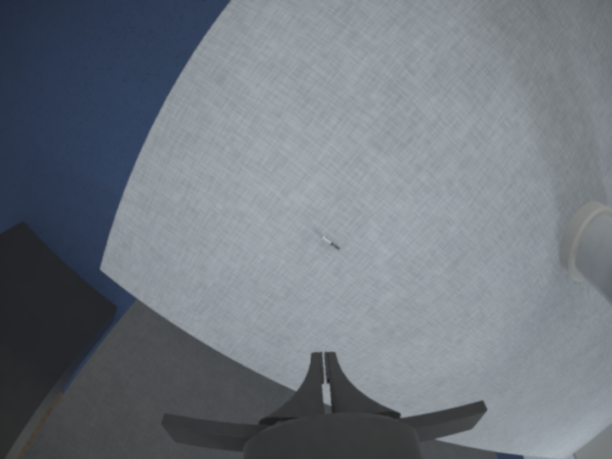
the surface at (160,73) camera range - 749 mm
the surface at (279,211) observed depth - 225 mm
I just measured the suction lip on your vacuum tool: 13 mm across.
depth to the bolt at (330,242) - 230 mm
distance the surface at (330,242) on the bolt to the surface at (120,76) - 995 mm
